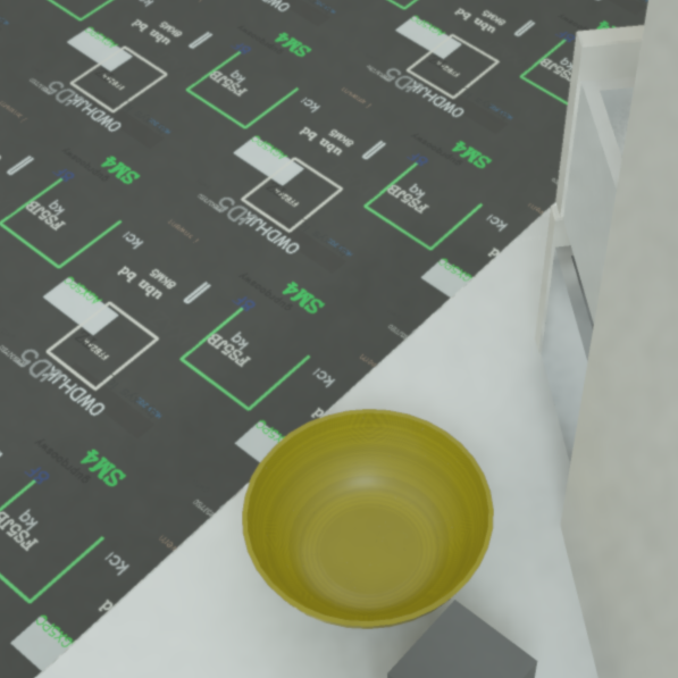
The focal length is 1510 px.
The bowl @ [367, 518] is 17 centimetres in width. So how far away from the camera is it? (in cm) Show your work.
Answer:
True size ≈ 17.0 cm, as given
Edge pixels: (285, 600), (450, 434)
Size in pixels = √((450 - 285)² + (600 - 434)²) = 234 px
Depth = focal length × true size / size in pixels = 1510 × 17.0 / 234 = 109.7 cm
